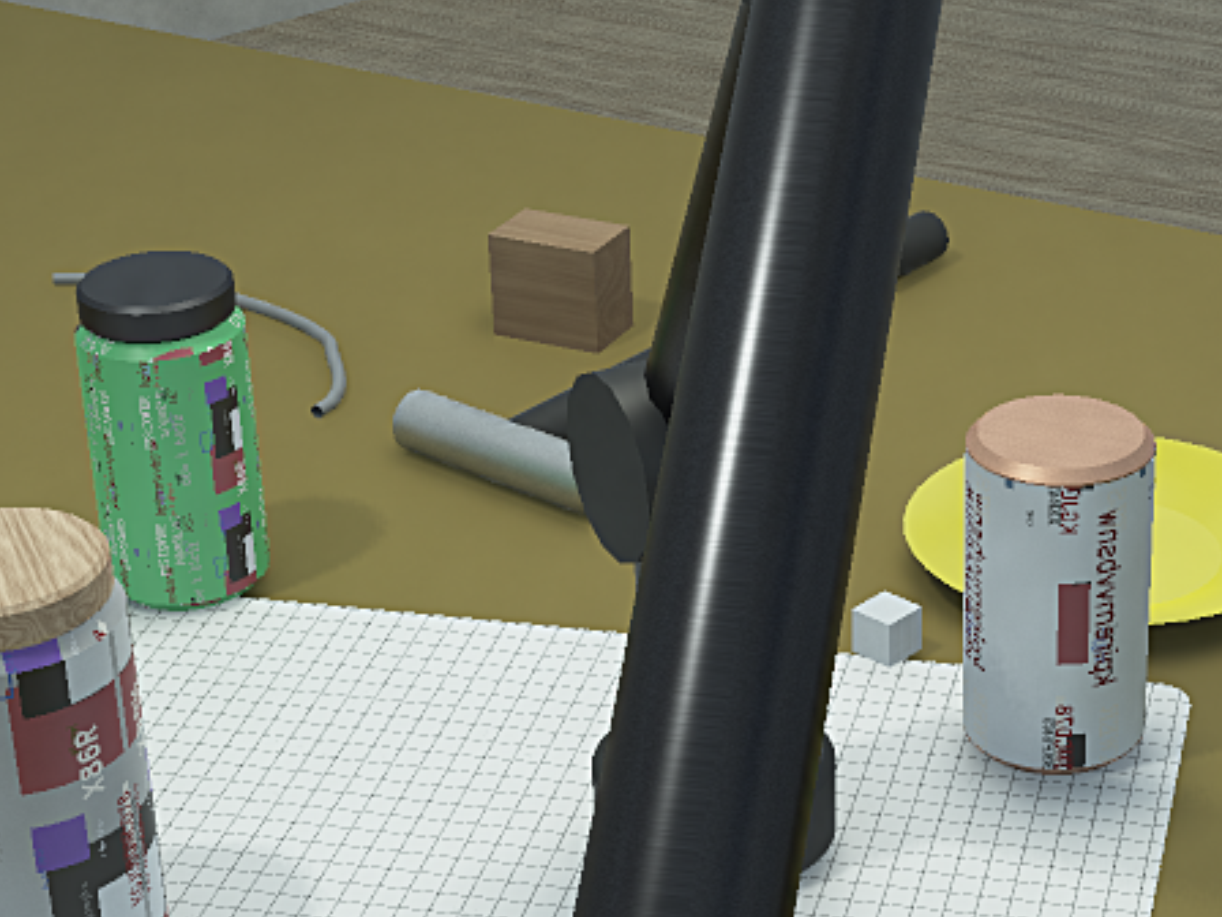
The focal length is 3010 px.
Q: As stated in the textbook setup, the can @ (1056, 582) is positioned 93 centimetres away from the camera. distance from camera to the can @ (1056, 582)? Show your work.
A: Distance from the camera = 93.0 cm (as stated)
So the depth is 93.0 cm.
